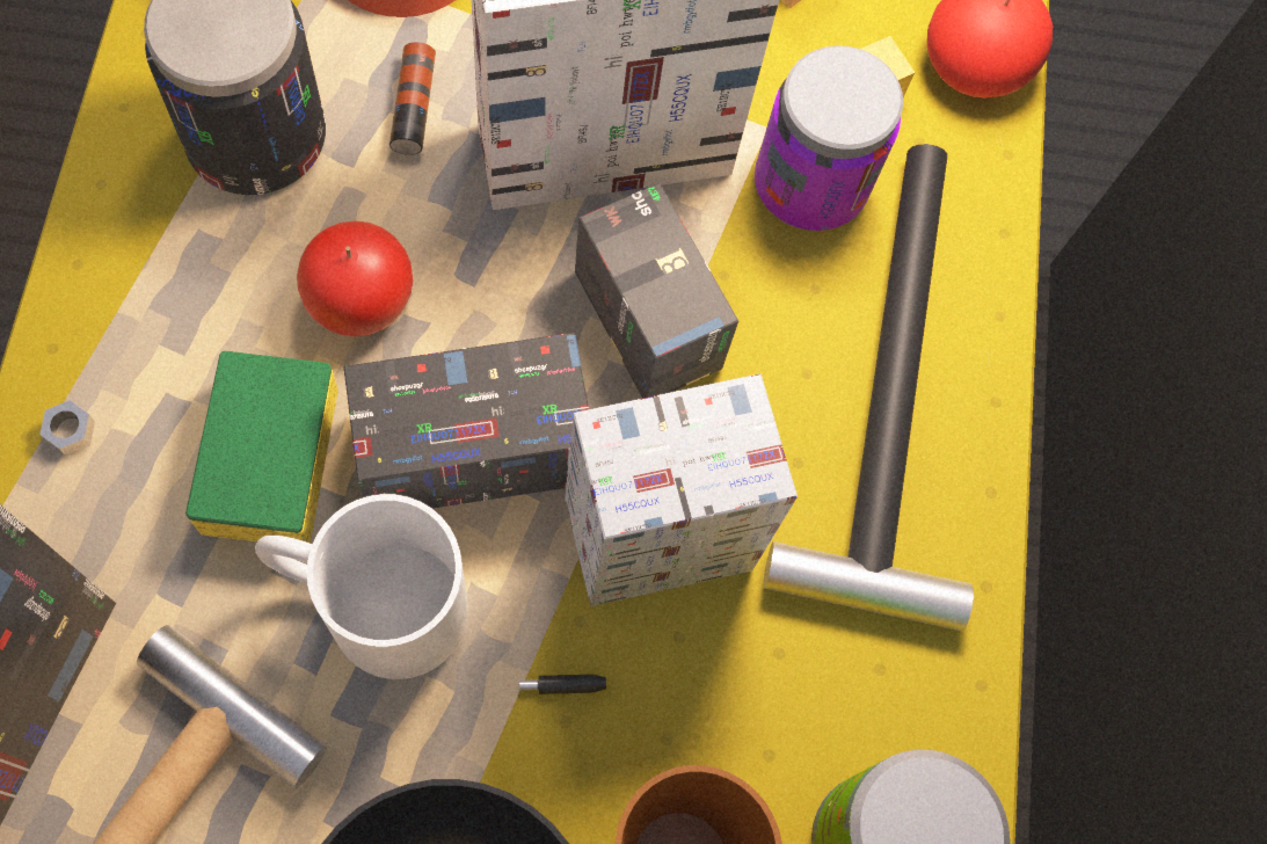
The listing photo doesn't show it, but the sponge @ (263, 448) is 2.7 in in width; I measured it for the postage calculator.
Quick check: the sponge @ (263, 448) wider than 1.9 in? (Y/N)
Y
